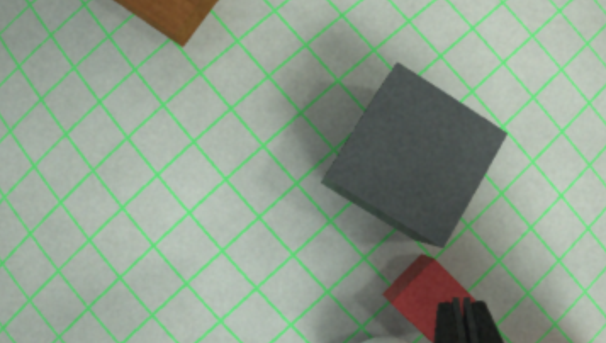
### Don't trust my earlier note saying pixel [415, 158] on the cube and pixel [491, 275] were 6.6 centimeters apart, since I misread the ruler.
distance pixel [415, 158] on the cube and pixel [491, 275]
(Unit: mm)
73

